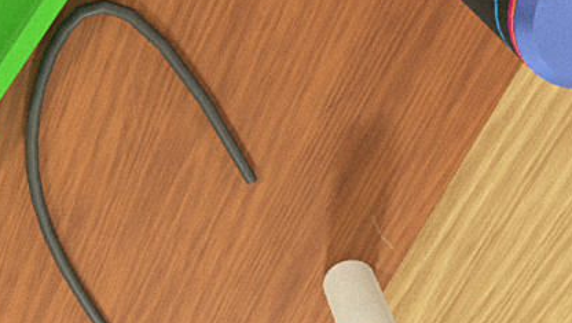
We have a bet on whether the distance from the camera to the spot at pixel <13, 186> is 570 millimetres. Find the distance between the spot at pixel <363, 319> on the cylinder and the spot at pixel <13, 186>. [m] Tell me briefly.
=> Somewhere around 0.171m.
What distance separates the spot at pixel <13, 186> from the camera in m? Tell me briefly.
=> Approximately 0.419m.
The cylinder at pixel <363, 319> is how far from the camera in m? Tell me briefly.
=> 0.433m, roughly.
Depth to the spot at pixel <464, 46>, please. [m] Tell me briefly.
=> Roughly 0.427m.
